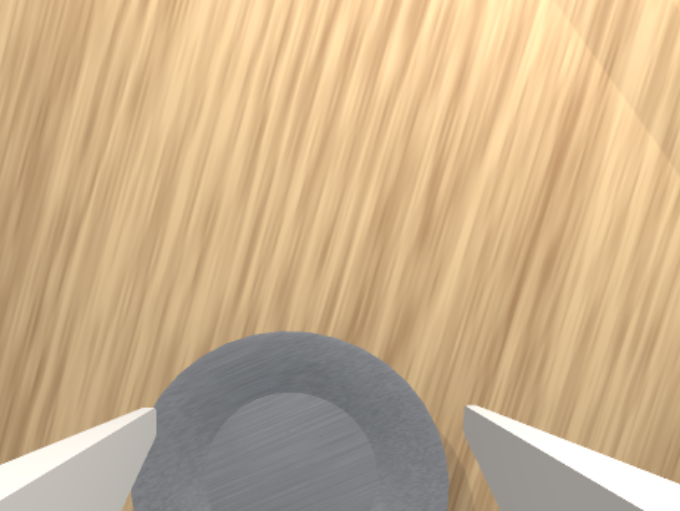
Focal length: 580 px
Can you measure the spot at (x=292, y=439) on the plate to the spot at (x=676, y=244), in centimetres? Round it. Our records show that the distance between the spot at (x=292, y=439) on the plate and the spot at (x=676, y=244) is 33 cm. I get 33 cm.
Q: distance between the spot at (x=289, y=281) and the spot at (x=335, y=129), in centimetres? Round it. It comes to 12 cm.
